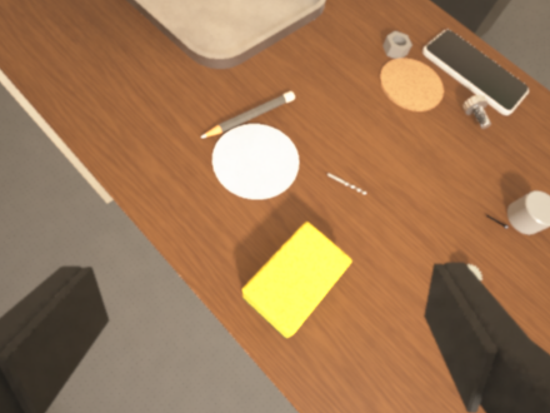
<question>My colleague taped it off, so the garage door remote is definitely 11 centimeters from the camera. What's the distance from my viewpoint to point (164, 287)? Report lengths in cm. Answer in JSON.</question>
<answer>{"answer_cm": 120.9}</answer>
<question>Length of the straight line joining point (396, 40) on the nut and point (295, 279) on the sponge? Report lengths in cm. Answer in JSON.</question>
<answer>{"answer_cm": 38}</answer>
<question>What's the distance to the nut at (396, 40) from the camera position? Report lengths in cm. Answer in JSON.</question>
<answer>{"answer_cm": 46.9}</answer>
